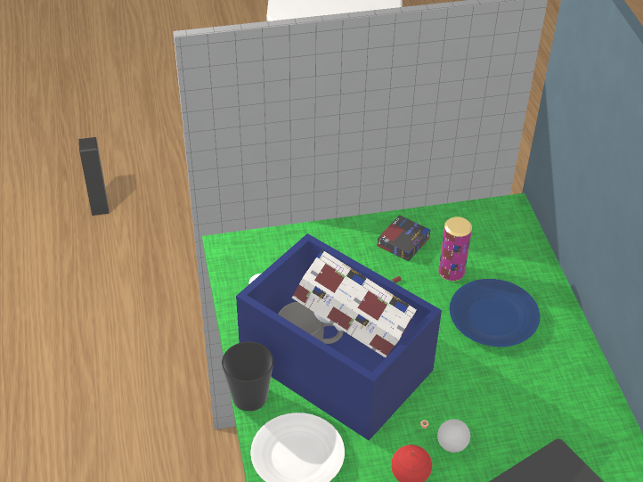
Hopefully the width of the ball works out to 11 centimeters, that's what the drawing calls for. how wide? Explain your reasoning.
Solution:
Depth: about 183.9 cm
Opposite edges: (437, 436), (469, 436)
Apparent span = 469 - 437 = 32 px
Focal length: about 1070 px
True span = depth * apparent span / focal length = 183.9 * 32 / 1070 = 5.5 cm
